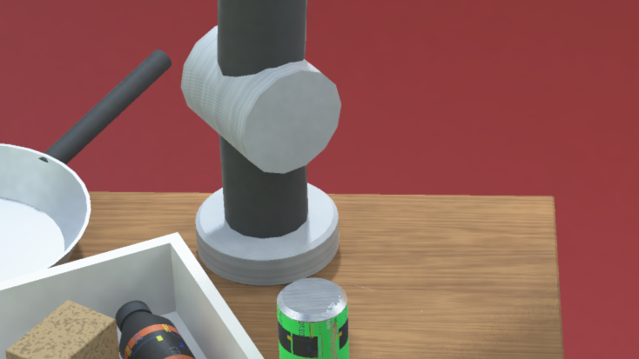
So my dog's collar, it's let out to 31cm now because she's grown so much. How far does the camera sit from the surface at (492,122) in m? 3.6 meters.
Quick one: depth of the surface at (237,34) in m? 1.68 meters.
